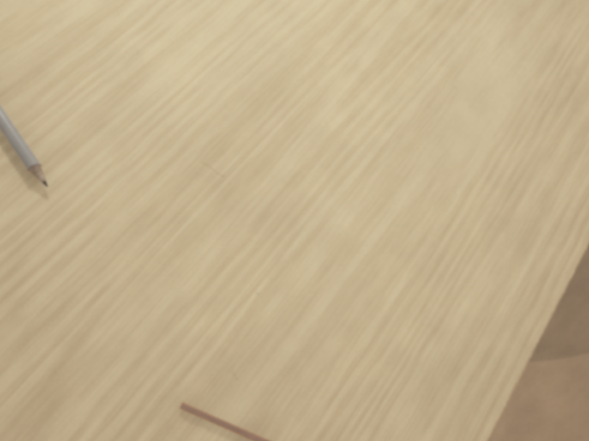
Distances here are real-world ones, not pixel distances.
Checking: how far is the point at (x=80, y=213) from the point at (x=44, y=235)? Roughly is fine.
2 cm
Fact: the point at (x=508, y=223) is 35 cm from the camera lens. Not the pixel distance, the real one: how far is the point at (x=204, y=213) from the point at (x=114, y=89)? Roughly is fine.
10 cm
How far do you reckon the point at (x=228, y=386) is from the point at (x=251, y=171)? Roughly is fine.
13 cm
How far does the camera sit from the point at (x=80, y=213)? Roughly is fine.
30 cm
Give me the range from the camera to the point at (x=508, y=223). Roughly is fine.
35 cm
